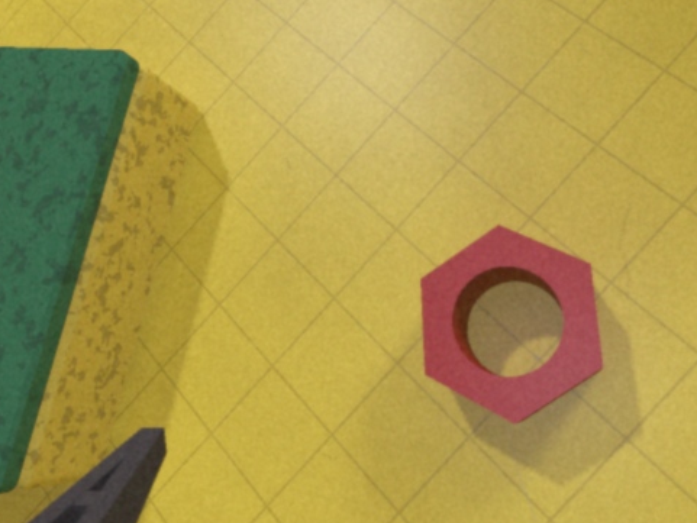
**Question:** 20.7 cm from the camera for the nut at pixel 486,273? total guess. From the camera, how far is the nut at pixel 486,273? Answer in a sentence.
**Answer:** The distance between the lens and the nut at pixel 486,273 is 11.9 cm.

